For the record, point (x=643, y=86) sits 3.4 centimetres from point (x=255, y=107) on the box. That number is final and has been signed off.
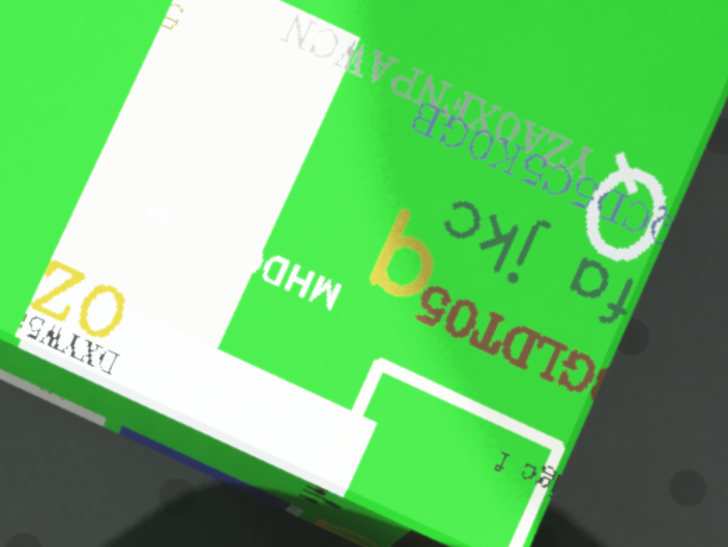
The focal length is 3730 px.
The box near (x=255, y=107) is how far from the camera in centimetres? about 32.2 centimetres
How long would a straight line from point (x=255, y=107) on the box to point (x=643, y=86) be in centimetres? 3.4 centimetres
